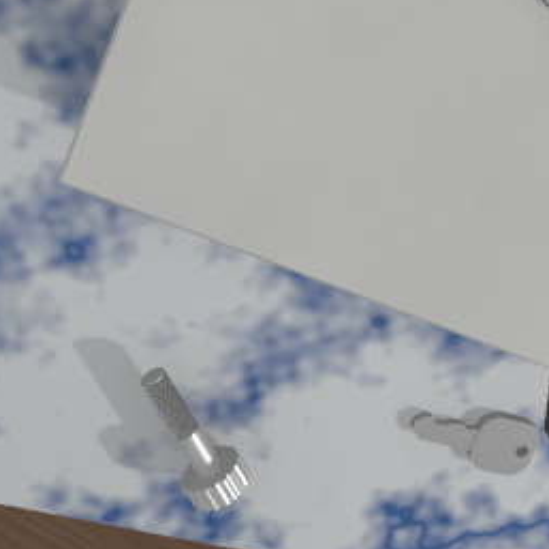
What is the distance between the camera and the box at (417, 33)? approximately 0.176m
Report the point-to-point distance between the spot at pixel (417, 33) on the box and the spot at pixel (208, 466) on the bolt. approximately 0.144m
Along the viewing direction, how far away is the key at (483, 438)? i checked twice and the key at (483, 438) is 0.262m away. 0.262m
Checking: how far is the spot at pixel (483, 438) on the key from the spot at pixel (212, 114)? approximately 0.14m
